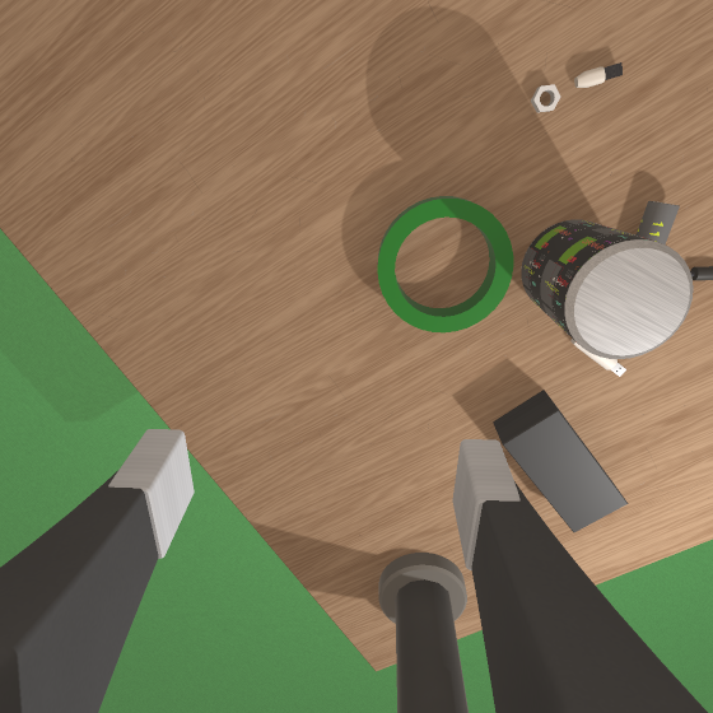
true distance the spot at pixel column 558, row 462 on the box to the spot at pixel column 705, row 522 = 192 mm.
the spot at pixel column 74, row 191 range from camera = 395 mm.
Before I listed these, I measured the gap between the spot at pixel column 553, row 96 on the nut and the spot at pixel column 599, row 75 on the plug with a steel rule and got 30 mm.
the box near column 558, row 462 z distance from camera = 417 mm.
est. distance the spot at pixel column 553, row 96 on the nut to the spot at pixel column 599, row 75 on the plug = 30 mm.
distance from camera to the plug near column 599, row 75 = 338 mm.
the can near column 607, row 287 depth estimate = 292 mm.
